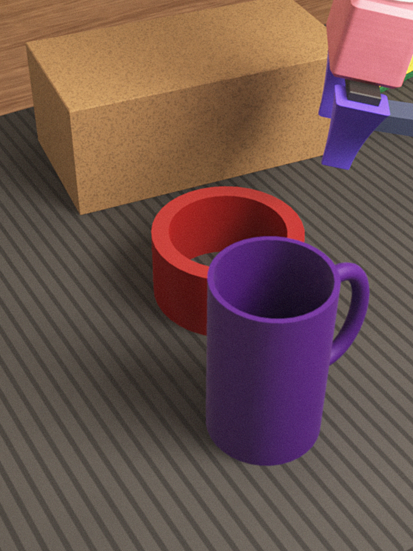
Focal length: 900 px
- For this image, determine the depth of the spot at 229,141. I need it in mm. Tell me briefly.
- Roughly 684mm from the viewpoint.
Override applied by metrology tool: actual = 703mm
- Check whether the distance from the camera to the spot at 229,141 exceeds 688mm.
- Yes.
